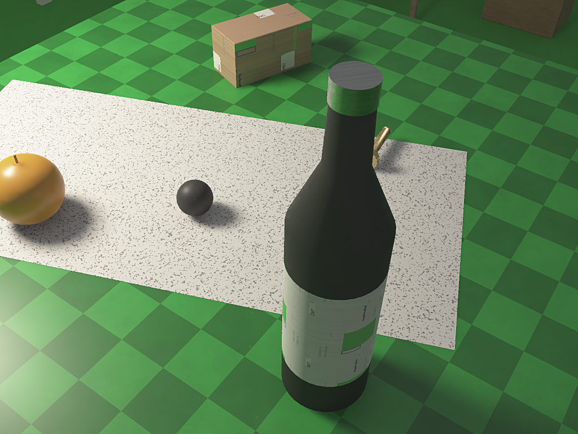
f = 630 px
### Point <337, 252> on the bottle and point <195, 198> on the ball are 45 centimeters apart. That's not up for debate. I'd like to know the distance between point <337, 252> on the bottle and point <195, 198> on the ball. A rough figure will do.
45 centimeters.

